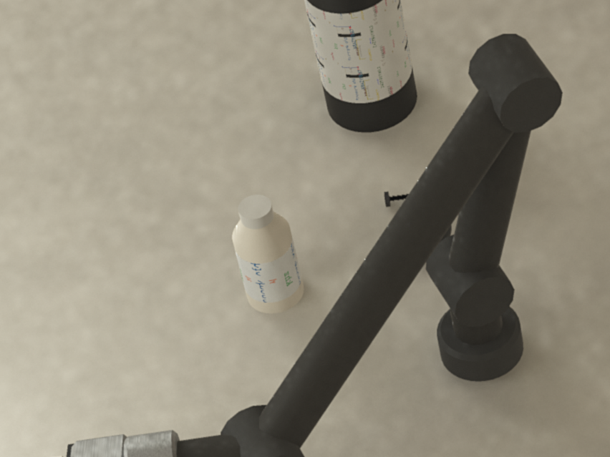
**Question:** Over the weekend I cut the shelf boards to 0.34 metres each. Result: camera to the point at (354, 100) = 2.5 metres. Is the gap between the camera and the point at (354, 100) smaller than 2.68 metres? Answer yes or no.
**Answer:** Yes

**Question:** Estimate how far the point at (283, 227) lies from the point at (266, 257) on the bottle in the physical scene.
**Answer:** In the real scene, the point at (266, 257) on the bottle and the point at (283, 227) are separated by 0.03 metres, point to point.

